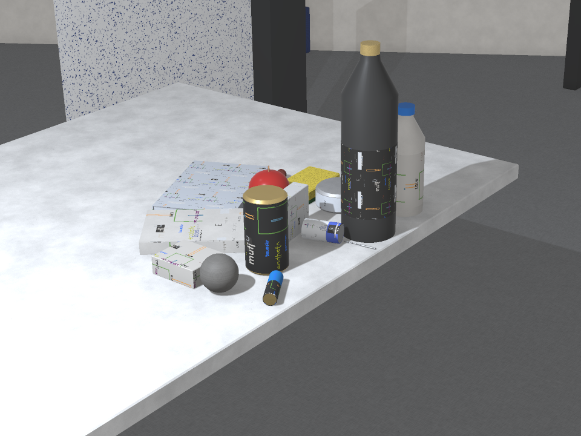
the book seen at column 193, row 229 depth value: 1.7 metres.
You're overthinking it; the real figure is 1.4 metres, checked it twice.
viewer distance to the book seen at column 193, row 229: 1.4 metres.
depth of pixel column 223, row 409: 2 metres.
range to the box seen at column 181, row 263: 1.3 metres.
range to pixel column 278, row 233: 1.3 metres.
